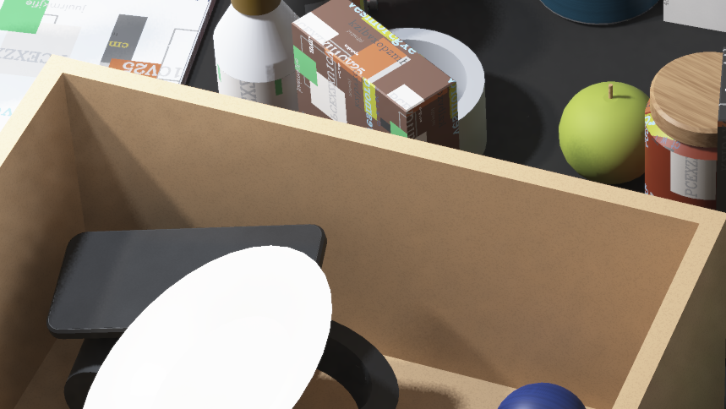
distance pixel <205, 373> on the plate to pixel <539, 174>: 0.7 ft
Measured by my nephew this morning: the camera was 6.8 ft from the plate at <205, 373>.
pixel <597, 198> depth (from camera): 6.8 ft
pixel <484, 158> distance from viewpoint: 6.9 ft
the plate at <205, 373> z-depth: 6.8 ft
